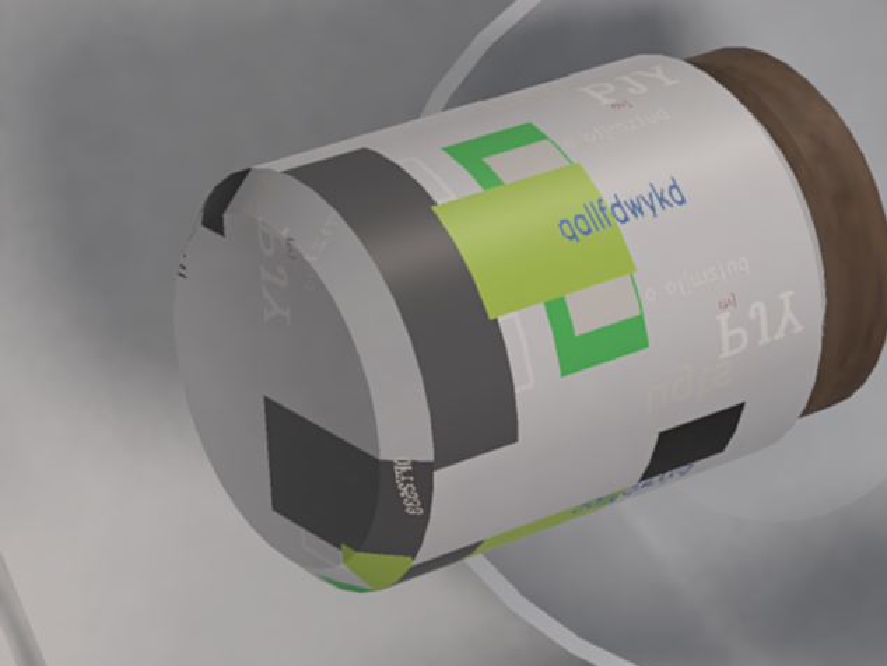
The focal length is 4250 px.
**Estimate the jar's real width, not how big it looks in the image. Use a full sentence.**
Edge to edge, the jar spans 2.7 inches.

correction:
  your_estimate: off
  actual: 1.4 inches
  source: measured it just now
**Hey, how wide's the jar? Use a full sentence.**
The jar measures 1.4 inches across.

